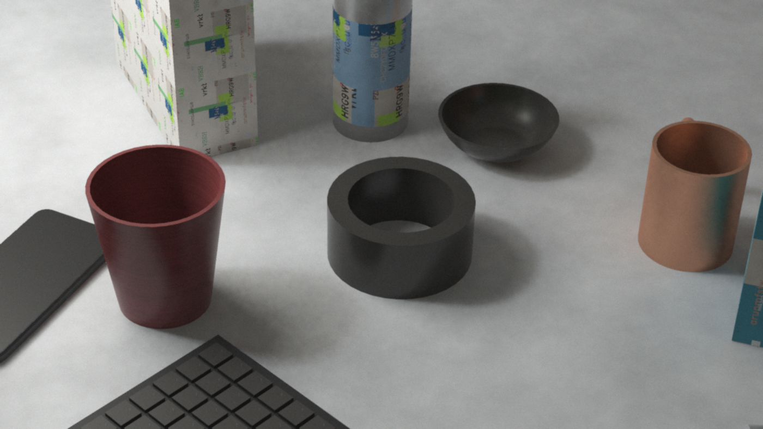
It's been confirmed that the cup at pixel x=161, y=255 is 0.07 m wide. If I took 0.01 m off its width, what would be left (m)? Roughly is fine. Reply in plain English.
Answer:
That would be 0.06 m.
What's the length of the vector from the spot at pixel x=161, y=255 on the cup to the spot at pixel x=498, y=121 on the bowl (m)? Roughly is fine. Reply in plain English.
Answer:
Straight line: 0.31 m.
